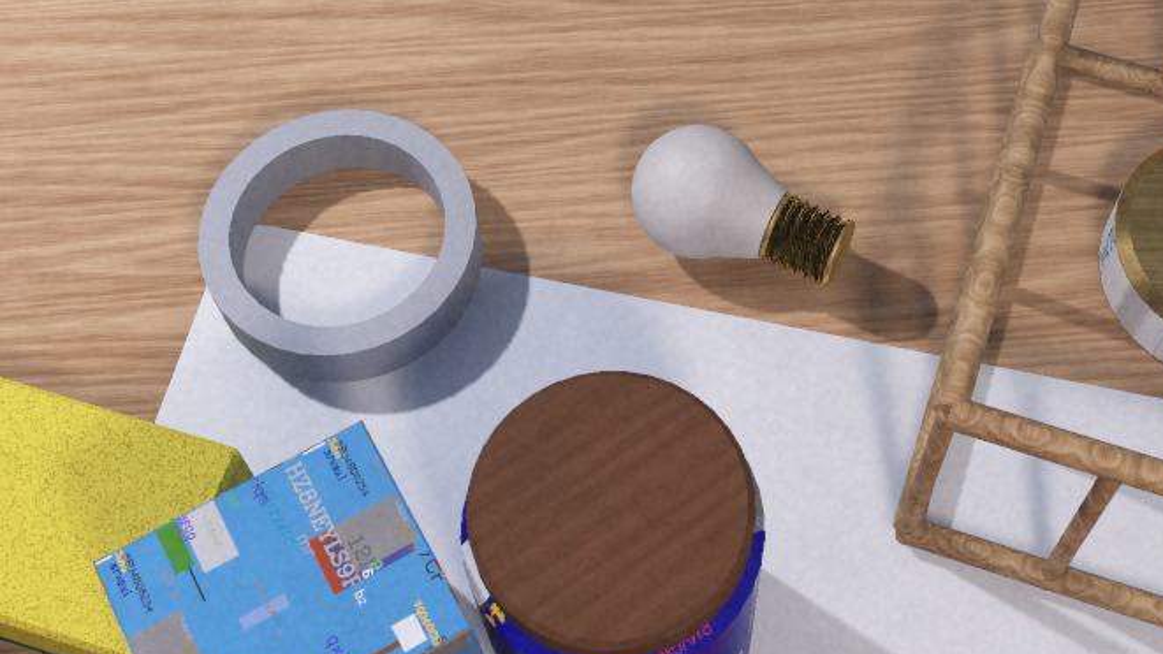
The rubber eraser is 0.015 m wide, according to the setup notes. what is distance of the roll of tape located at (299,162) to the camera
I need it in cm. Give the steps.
Actual span ≈ 9.6 cm
Opposite edges: (219, 307), (468, 183)
Apparent span = √((468 − 219)² + (307 − 183)²) = 278 px
Focal length ≈ 1760 px
Distance = focal length × actual span ÷ apparent span = 1760 × 9.6 ÷ 278 = 60.8 cm
